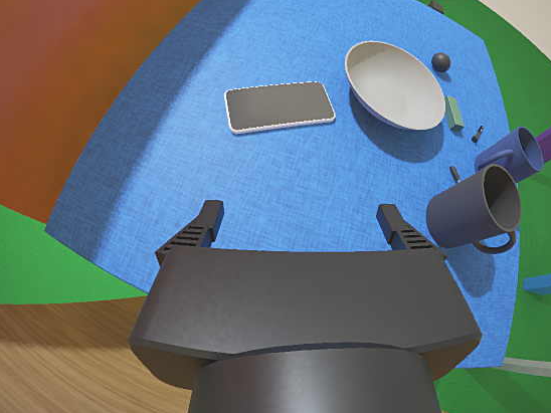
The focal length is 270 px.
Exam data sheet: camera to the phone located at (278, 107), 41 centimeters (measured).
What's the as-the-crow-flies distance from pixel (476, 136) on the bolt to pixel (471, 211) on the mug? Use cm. 28.1 cm.
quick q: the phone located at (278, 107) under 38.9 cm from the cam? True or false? False.
